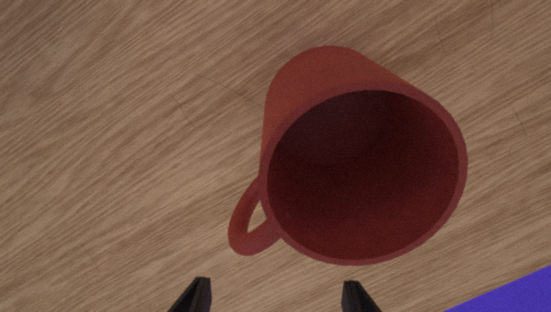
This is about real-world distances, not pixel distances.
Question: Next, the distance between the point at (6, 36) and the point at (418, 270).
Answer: As the crow flies, the point at (6, 36) to the point at (418, 270) is 29.3 centimetres.

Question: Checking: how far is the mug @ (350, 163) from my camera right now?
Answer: The depth of the mug @ (350, 163) is 20.8 centimetres.

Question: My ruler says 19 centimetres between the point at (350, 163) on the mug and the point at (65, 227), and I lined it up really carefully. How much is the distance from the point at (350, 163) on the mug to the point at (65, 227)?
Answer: The point at (350, 163) on the mug and the point at (65, 227) are 19 centimetres apart.

